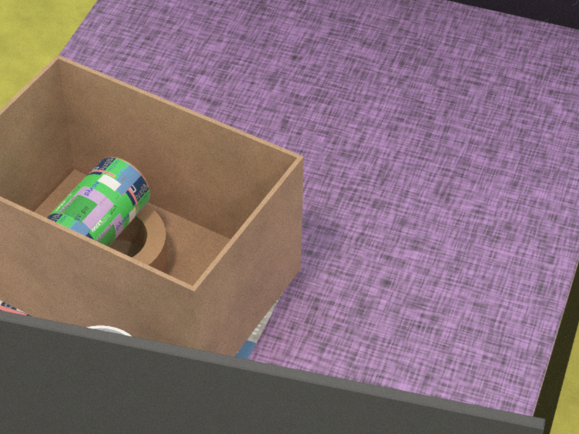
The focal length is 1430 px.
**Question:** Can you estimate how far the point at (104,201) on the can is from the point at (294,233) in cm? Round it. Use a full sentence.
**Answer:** Taking depth into account, the point at (104,201) on the can and the point at (294,233) are 20 cm apart.

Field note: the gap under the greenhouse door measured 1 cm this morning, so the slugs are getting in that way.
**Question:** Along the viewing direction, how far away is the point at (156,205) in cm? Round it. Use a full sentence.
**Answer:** The distance between the lens and the point at (156,205) is 159 cm.

